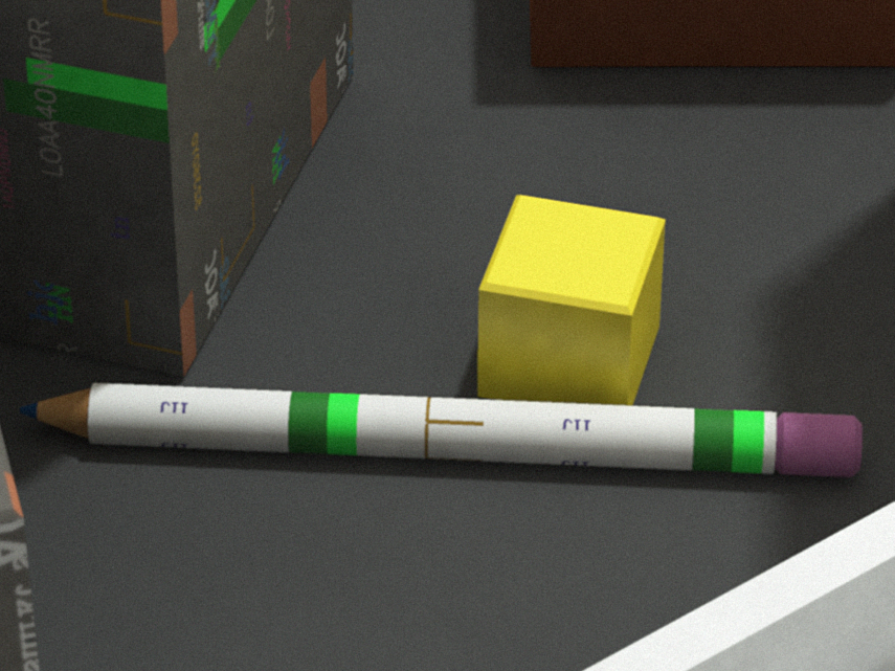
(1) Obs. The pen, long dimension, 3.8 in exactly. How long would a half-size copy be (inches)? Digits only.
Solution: 1.9
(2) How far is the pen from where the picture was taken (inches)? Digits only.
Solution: 16.3
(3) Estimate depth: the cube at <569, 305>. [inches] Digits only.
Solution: 16.2
